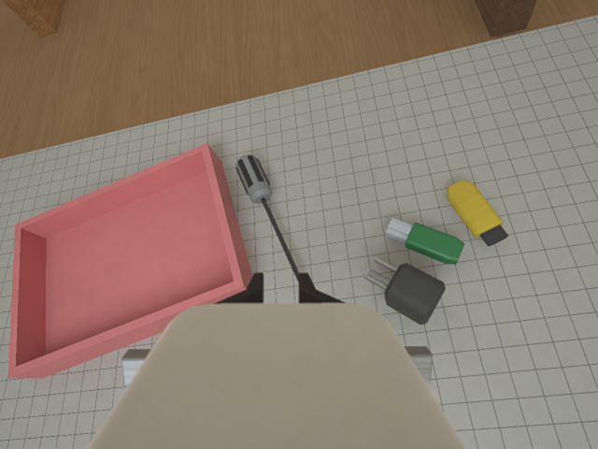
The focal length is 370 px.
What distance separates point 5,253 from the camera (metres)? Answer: 0.338 m
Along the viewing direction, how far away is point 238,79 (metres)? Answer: 1.242 m
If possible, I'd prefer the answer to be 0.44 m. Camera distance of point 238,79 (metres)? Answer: 1.242 m
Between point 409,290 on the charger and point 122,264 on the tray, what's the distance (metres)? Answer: 0.226 m
